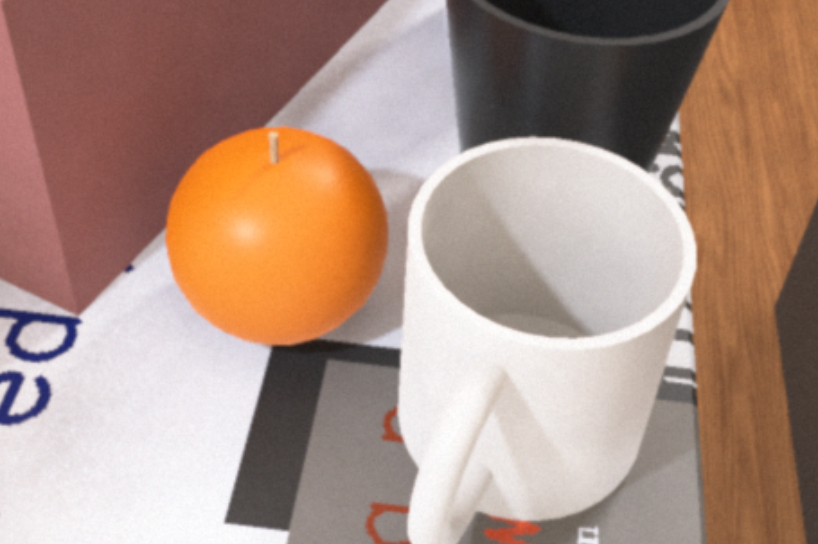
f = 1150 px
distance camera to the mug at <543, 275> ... 13.9 inches
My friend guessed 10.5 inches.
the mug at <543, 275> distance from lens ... 13.9 inches
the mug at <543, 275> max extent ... 4.1 inches
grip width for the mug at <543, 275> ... 2.7 inches
